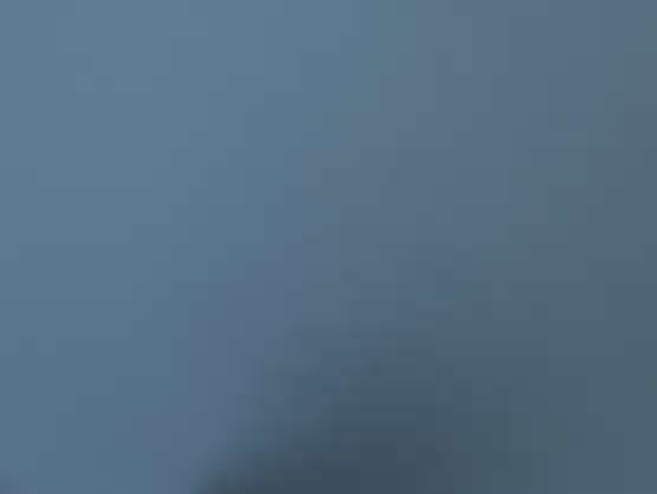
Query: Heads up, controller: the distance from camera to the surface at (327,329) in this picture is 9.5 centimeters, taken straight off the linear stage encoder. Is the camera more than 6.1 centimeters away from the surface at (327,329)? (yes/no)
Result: Yes.
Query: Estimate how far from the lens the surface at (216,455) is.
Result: About 10.6 centimeters.
